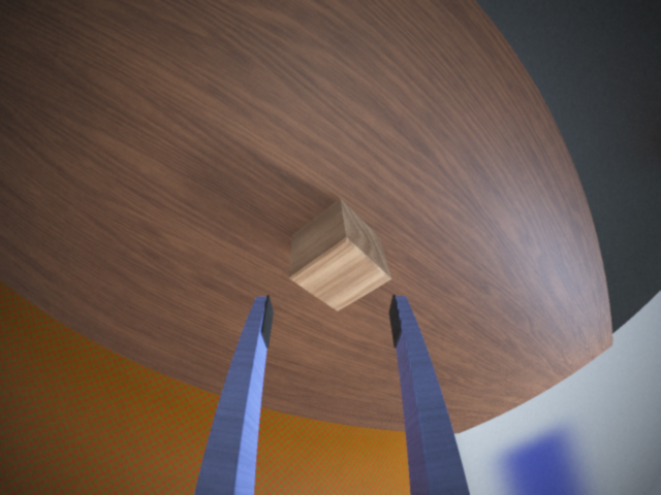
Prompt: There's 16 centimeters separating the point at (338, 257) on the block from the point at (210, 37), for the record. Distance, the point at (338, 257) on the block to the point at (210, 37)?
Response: 16 centimeters.

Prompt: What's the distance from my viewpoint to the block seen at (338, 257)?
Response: 18 centimeters.

